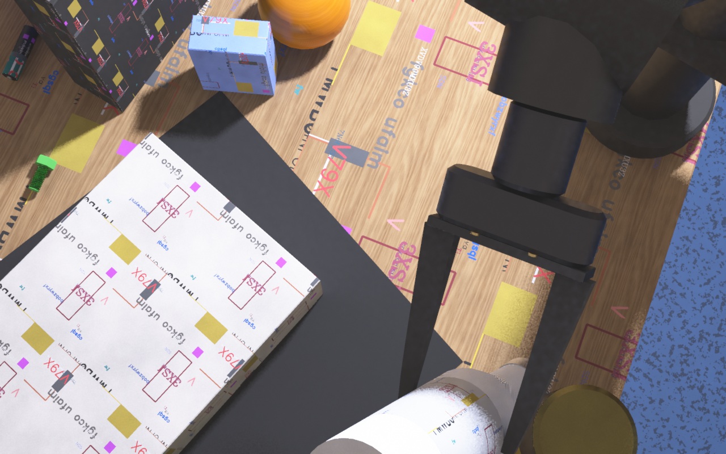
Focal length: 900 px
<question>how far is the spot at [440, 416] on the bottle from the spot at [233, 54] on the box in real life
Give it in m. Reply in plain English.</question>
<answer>Straight-line distance, the spot at [233, 54] on the box to the spot at [440, 416] on the bottle: 0.392 metres.</answer>
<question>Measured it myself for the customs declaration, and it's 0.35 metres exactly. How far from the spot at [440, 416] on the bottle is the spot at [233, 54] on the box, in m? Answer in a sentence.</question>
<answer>Measured in 3D, the distance from the spot at [233, 54] on the box to the spot at [440, 416] on the bottle is 0.35 metres.</answer>
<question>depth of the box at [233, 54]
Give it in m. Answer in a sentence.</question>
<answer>Along the camera's viewing axis, the box at [233, 54] is 0.655 metres out.</answer>
